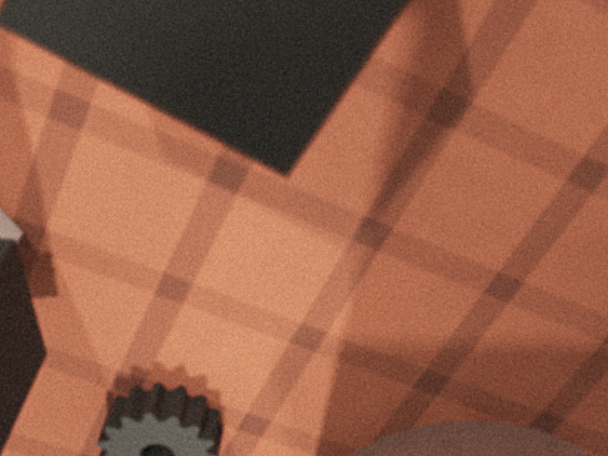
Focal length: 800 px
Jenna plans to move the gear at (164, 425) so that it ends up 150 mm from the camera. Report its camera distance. 147 mm
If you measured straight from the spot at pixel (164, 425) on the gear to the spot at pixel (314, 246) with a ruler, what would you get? 44 mm
